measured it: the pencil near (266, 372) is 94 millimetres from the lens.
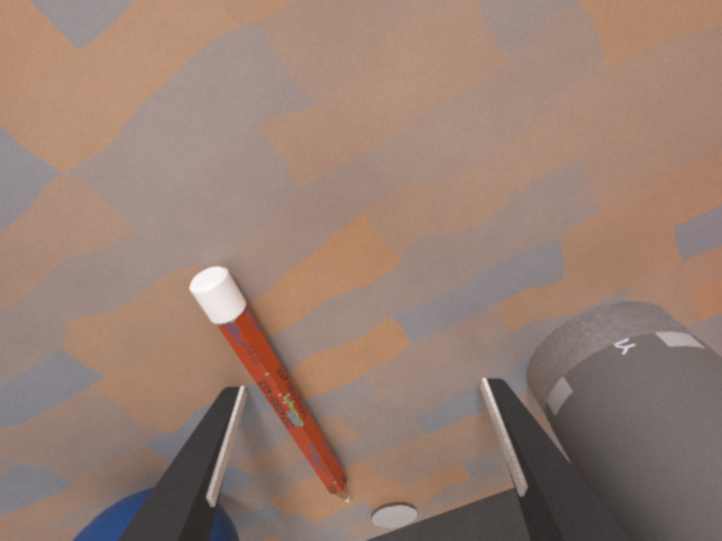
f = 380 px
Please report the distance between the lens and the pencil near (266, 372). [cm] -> 9.4 centimeters.
